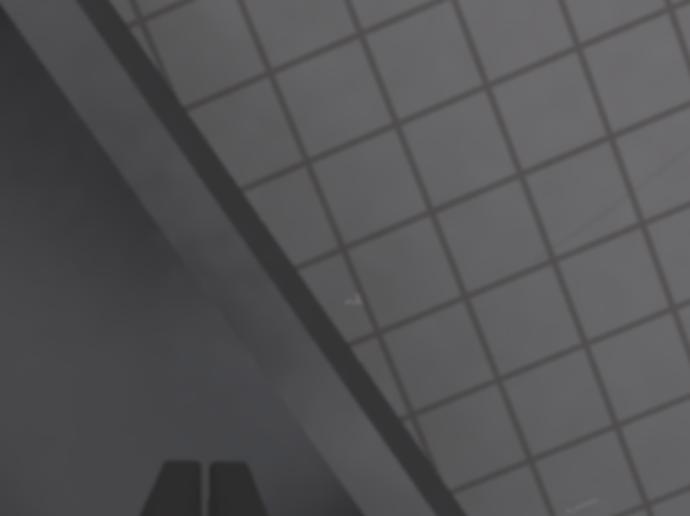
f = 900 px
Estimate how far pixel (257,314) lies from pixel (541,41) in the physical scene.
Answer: around 95 mm
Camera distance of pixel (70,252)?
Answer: around 168 mm
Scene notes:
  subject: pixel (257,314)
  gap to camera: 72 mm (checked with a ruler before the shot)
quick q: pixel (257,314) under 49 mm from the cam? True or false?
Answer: false
